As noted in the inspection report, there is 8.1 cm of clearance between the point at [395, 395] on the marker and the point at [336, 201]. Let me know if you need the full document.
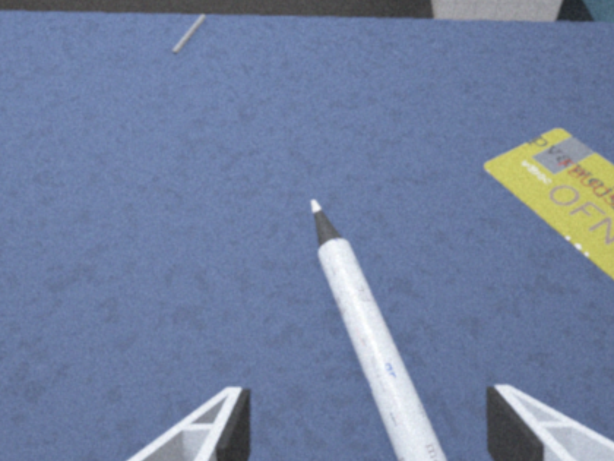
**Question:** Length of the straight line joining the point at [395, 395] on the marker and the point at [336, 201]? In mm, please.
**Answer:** 81 millimetres

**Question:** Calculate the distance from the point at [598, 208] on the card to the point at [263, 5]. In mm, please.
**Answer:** about 1269 millimetres

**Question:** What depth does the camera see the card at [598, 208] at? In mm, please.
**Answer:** about 191 millimetres

